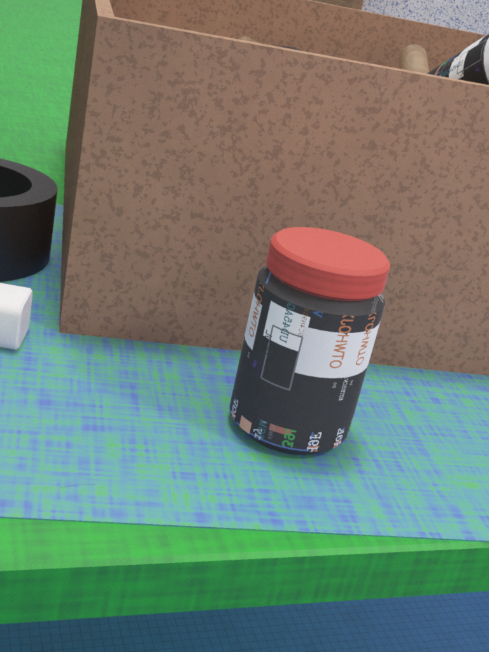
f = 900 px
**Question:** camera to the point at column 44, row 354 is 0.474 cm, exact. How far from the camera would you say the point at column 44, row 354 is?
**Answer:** That 0.474 cm doesn't fit this picture. I'd estimate 0.474m.

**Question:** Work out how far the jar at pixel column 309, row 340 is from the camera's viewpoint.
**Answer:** 0.4m

